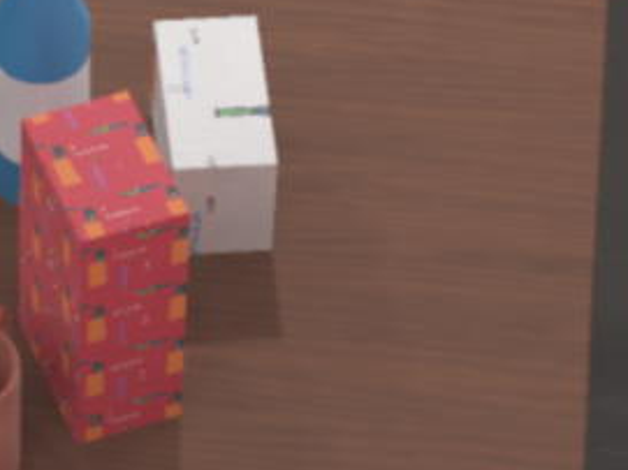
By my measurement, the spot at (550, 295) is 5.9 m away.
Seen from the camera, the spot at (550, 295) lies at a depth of 5.9 m.
